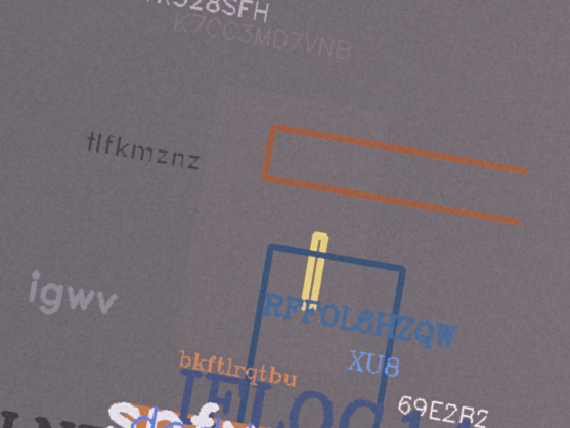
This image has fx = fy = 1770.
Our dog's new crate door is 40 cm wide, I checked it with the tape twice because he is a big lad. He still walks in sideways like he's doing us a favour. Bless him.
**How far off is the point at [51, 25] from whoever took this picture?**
Maybe 40.3 cm.

